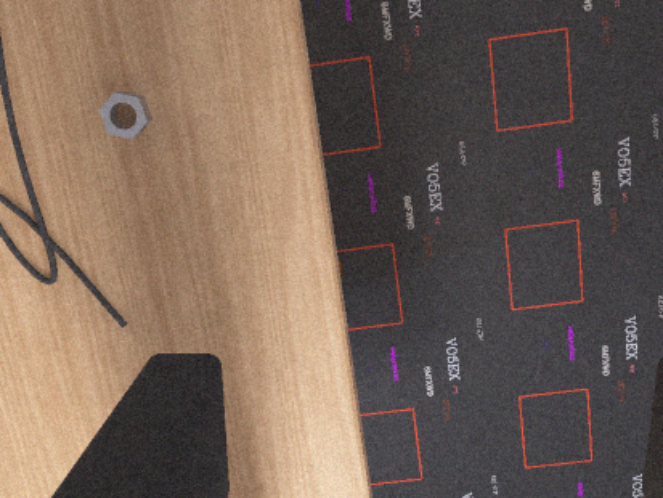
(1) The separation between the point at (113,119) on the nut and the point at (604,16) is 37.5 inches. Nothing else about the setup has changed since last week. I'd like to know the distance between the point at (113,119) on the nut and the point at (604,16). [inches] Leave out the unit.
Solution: 37.5
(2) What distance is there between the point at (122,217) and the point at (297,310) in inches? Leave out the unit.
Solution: 4.5
